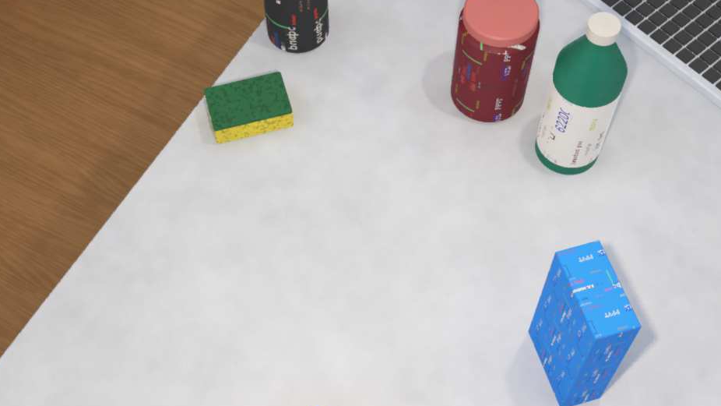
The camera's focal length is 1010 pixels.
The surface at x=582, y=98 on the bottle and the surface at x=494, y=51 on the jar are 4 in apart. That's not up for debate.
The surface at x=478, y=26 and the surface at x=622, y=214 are 10 in apart.
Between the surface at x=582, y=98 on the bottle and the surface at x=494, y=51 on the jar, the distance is 4 in.
